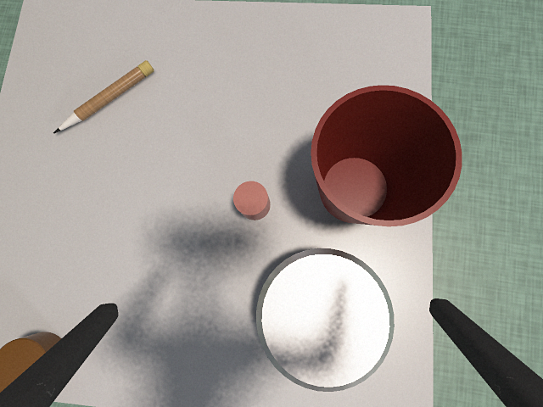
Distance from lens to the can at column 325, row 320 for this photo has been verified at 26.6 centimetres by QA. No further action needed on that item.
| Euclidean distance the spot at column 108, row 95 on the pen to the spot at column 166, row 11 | 12.8 centimetres. |
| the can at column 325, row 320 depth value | 26.6 centimetres. |
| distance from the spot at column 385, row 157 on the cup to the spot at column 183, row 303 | 24.7 centimetres. |
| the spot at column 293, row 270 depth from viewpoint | 27.5 centimetres. |
